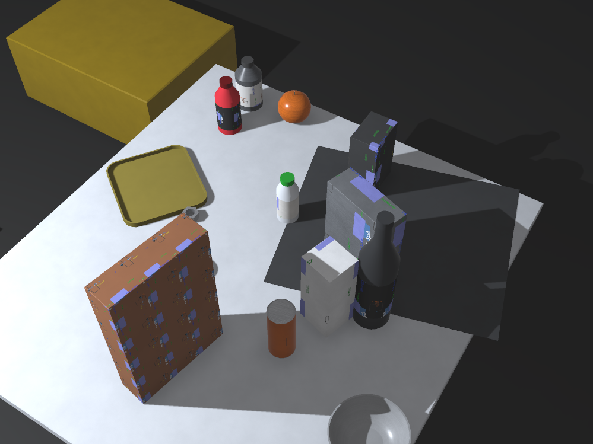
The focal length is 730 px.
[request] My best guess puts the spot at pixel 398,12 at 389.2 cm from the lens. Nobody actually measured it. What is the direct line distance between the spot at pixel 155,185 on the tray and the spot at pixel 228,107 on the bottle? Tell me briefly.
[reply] 24.8 cm
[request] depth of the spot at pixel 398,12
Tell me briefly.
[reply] Around 312.8 cm.
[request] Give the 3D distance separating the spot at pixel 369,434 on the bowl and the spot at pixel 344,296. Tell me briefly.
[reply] About 25 cm apart.
